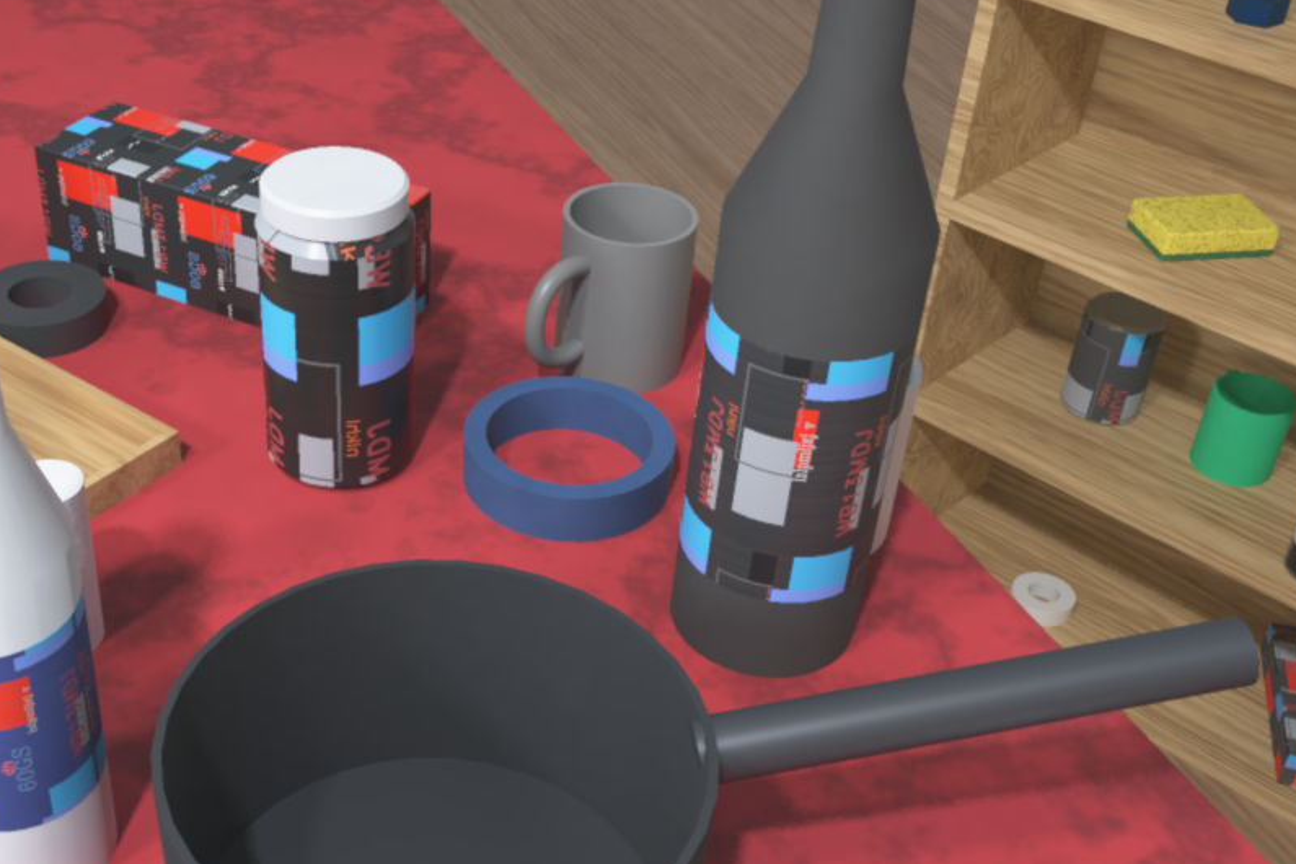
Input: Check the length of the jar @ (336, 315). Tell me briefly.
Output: About 150 millimetres.
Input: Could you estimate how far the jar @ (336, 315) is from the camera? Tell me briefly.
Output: 699 millimetres, roughly.
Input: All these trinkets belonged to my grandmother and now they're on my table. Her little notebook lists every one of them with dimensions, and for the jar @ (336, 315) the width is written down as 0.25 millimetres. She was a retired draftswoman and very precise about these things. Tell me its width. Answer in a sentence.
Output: Roughly 65 millimetres. The 0.25 millimetres figure must have the wrong number or unit.
